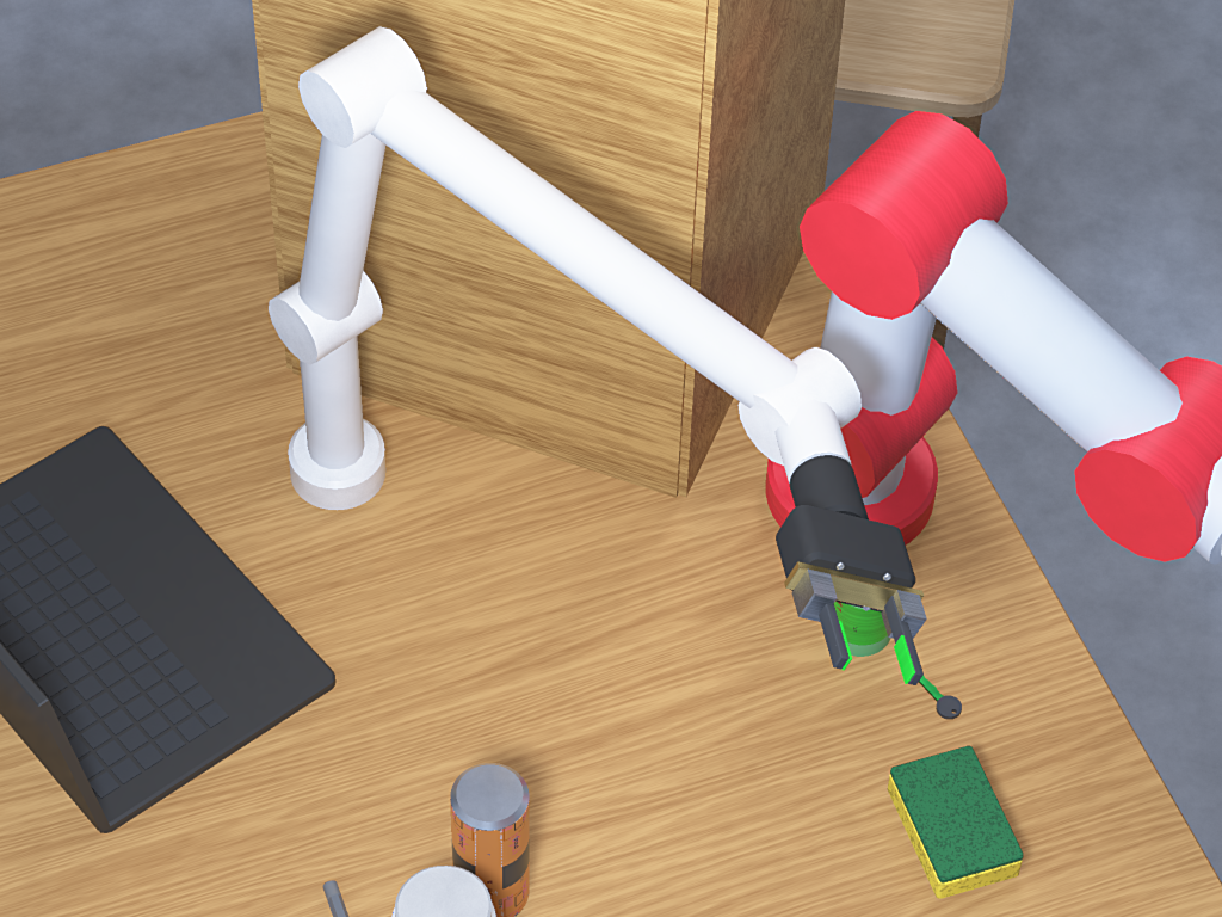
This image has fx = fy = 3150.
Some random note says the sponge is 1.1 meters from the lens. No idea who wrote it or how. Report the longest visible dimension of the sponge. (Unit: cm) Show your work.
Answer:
Distance ≈ 223.5 cm
Opposite edges: (926, 757), (984, 885)
Span in pixels = sqrt((984 - 926)^2 + (885 - 757)^2) = 141 px
Physical span = distance * span in pixels / focal length = 223.5 * 141 / 3150 = 10.0 cm
